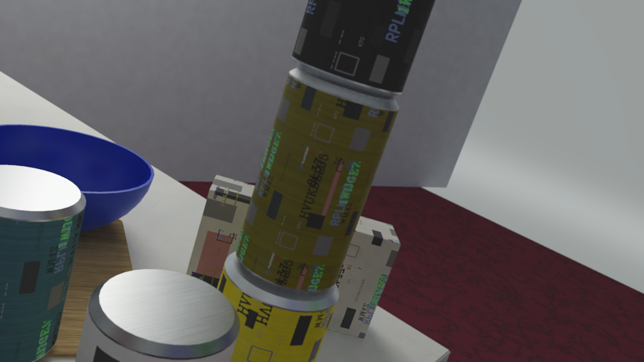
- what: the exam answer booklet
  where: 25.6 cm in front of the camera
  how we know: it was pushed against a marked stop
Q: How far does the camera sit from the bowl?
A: 61.6 cm
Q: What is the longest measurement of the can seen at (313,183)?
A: 12 cm
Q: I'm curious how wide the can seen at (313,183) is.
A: 6.3 cm
